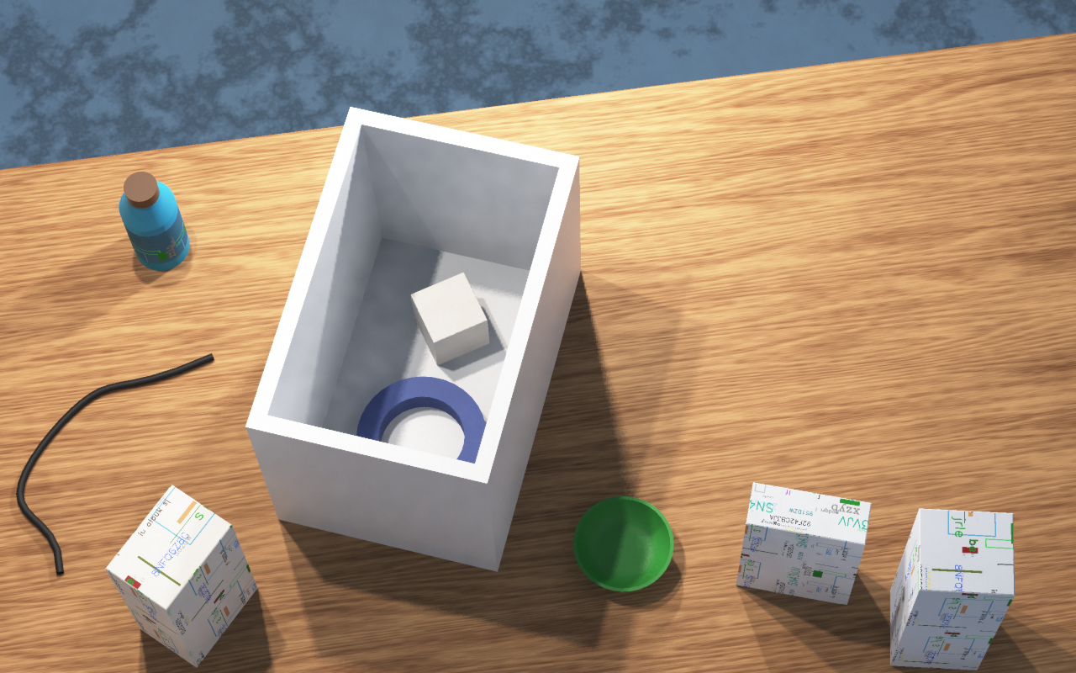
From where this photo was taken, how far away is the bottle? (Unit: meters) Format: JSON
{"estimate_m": 2.18}

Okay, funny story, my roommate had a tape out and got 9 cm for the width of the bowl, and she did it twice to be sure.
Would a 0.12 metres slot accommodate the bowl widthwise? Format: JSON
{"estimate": true}

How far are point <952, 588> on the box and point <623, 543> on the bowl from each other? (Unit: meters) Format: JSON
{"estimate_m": 0.36}

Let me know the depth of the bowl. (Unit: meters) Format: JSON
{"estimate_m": 2.24}

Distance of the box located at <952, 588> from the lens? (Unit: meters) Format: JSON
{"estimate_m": 1.99}

